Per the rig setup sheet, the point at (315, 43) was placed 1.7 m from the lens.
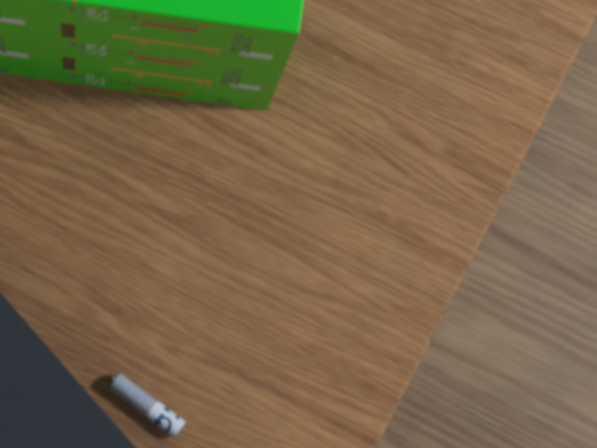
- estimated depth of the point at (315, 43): 1.7 m.
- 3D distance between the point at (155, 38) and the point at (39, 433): 0.22 m.
